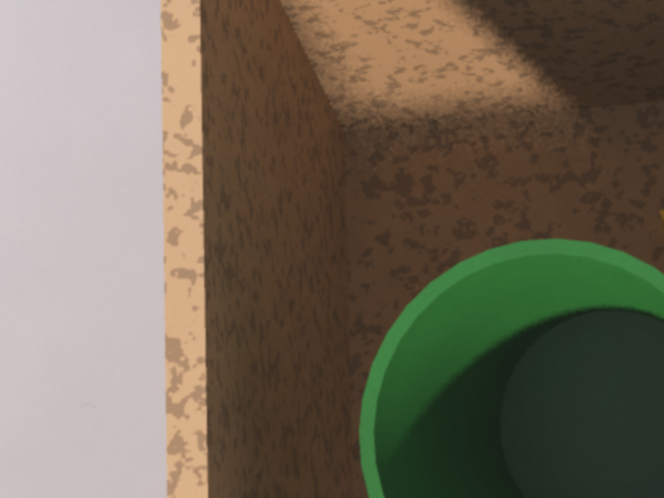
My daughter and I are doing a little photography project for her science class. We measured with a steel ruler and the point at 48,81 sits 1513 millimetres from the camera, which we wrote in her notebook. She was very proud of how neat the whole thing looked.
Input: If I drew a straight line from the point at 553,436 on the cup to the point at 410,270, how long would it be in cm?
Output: about 15 cm
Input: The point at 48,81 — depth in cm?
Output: 151.3 cm
